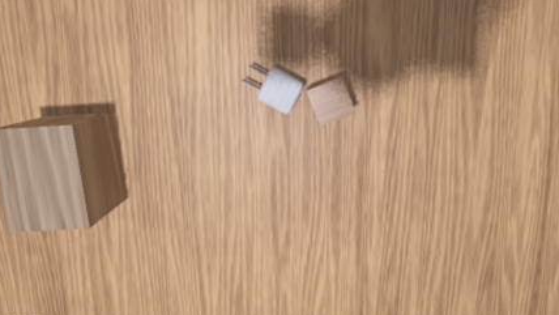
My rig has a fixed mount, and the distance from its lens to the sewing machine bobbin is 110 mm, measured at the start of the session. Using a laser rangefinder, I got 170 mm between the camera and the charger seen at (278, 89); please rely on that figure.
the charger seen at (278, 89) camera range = 170 mm.
